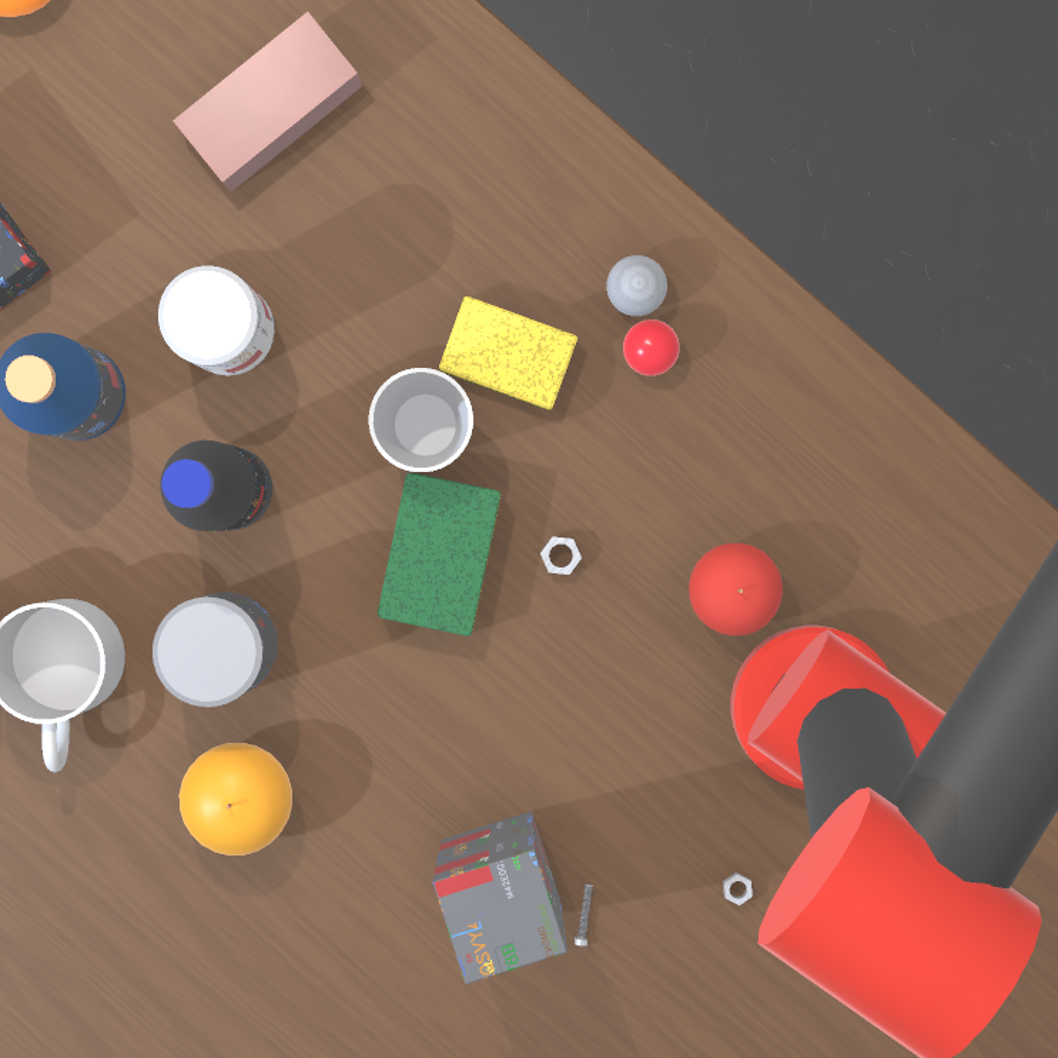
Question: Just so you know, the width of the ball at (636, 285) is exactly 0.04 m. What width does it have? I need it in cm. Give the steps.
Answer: Real size = 4.0 cm (your figure)
Answer: 4.0 cm
